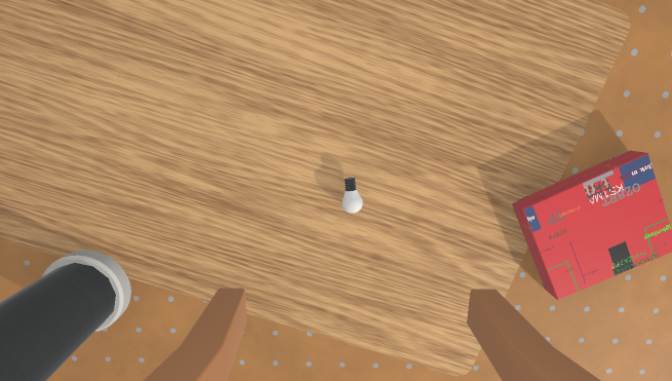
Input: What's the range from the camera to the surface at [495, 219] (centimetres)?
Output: It's roughly 45 centimetres from the lens.
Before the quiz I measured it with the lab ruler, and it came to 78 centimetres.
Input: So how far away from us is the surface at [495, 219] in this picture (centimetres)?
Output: Depth: 78 centimetres.
